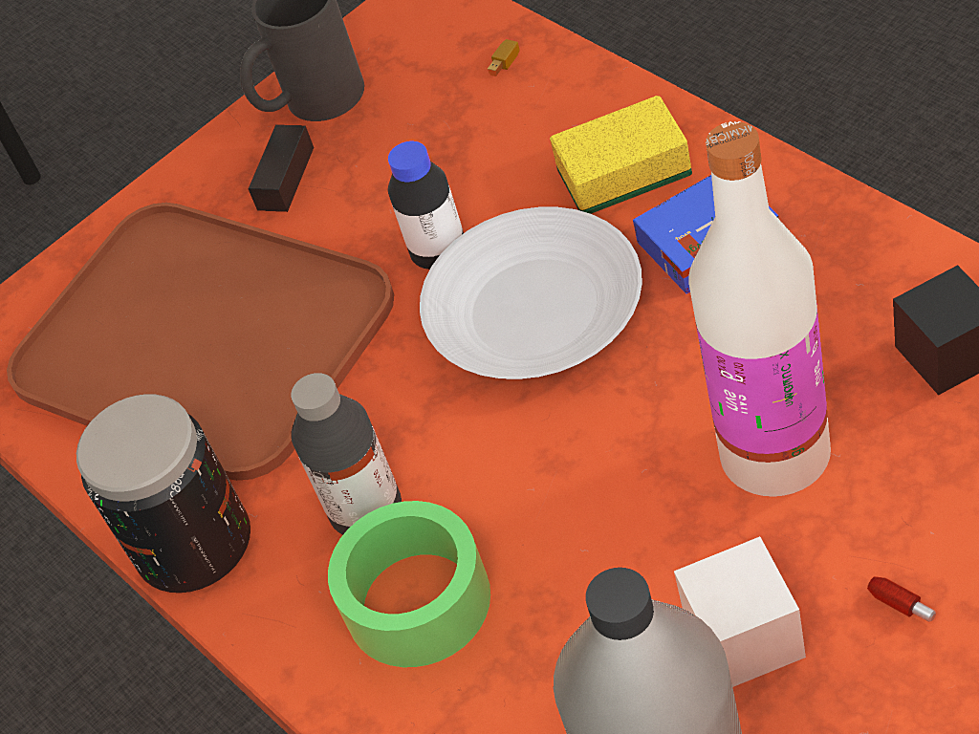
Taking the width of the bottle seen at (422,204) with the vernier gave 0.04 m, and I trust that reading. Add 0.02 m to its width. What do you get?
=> 0.06 m.
